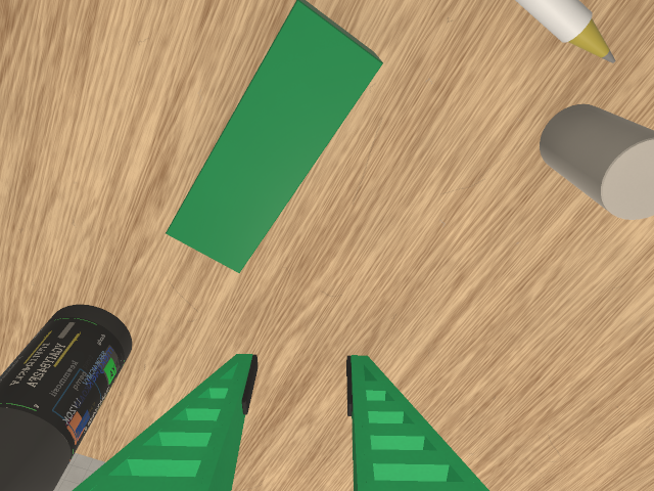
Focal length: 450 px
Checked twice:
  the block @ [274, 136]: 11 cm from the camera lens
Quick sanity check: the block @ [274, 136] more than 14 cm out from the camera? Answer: No
